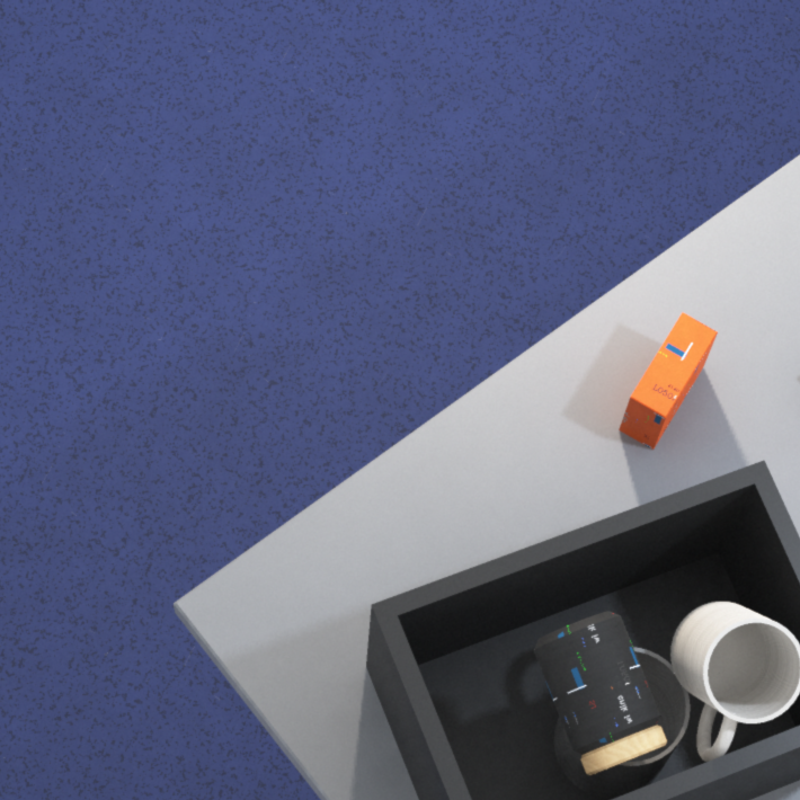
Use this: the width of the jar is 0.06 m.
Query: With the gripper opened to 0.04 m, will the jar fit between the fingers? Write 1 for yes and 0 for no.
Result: 0
